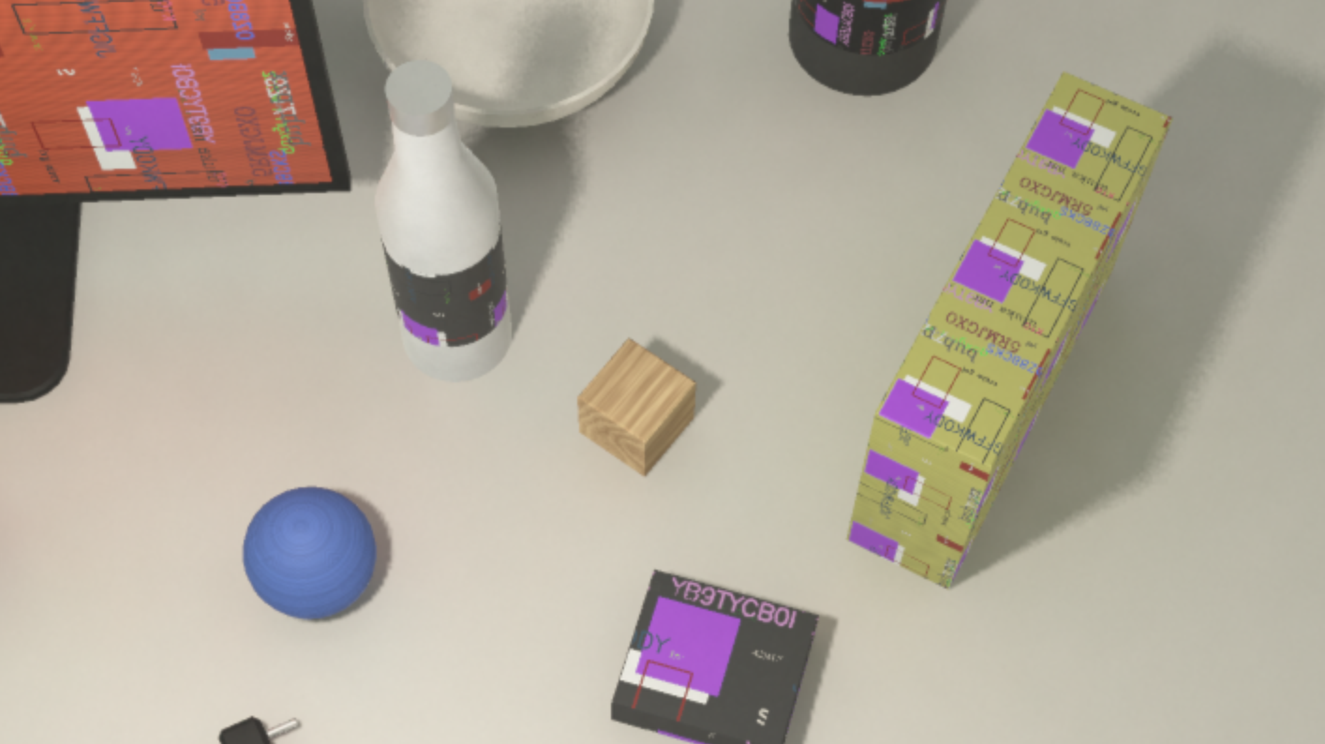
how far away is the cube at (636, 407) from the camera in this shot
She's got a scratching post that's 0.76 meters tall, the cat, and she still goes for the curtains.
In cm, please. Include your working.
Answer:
Physical size ≈ 5.5 cm
Edges: (594, 376), (678, 435)
Size in pixels = √((678 - 594)² + (435 - 376)²) = 103 px
Focal length ≈ 2130 px
Distance = focal length × physical size / size in pixels = 2130 × 5.5 / 103 = 113.7 cm
